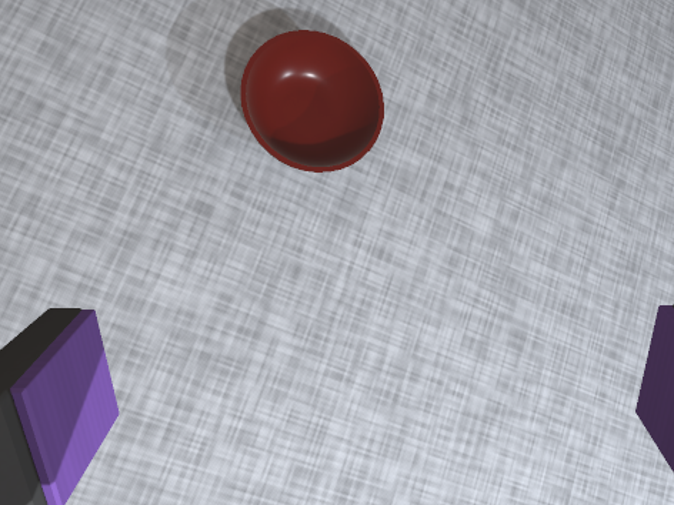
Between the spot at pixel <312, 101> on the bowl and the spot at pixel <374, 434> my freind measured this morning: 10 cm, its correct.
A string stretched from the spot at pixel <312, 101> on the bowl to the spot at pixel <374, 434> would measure 10 cm.
